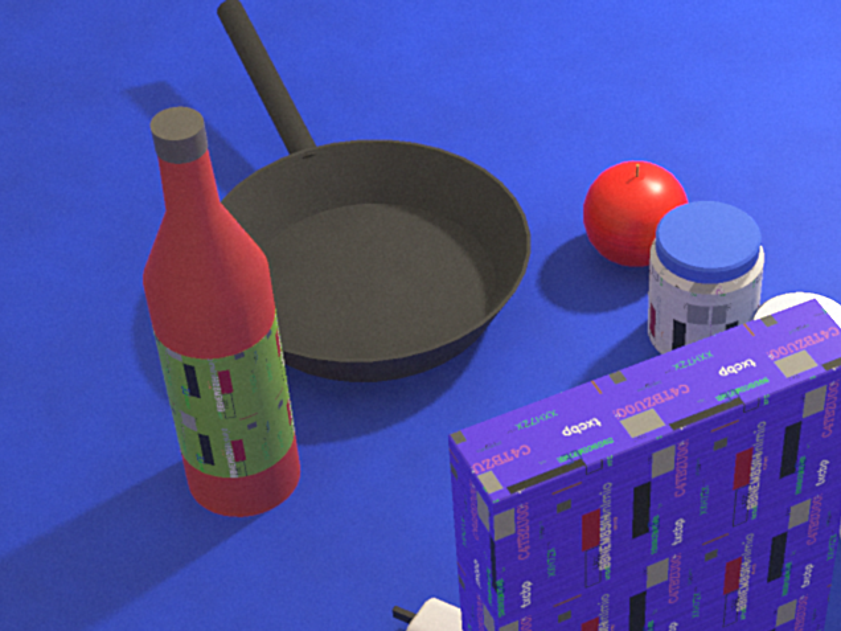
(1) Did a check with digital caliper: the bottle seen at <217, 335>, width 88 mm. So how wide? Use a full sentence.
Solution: For the bottle seen at <217, 335>, the width is 88 mm.
